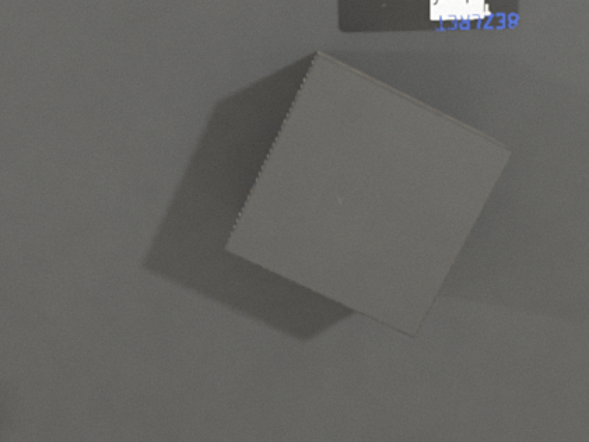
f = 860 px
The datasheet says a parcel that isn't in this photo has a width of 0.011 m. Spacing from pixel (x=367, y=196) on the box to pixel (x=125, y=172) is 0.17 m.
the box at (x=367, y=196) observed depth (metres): 0.43
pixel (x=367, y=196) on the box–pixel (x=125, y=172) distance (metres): 0.17
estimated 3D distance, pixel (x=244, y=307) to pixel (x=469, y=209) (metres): 0.17
